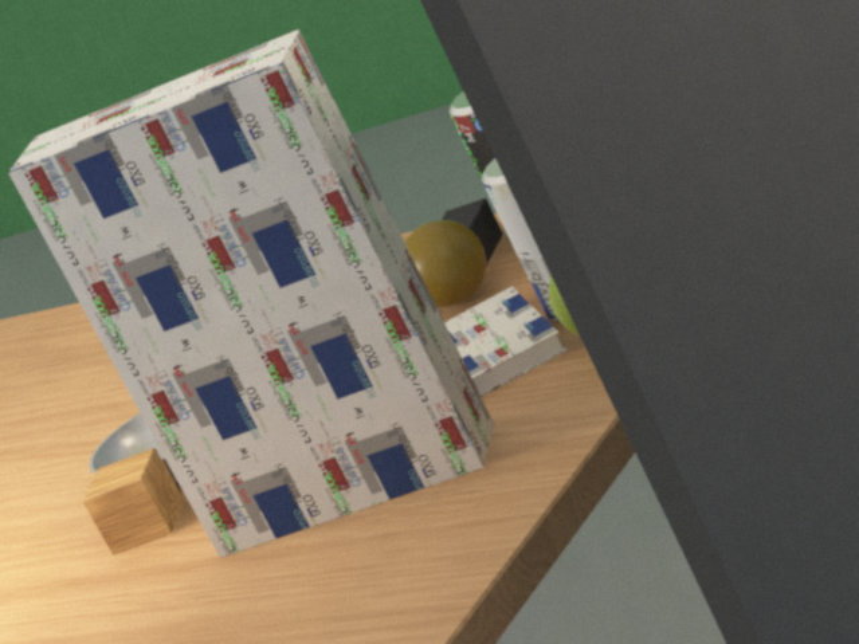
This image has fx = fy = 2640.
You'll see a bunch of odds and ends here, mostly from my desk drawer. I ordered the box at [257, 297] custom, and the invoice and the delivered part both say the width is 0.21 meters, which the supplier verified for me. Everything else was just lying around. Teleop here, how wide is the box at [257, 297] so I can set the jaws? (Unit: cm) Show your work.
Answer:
True span = 21.0 cm (from the question)
There's nothing to calculate: the width is 21.0 cm.
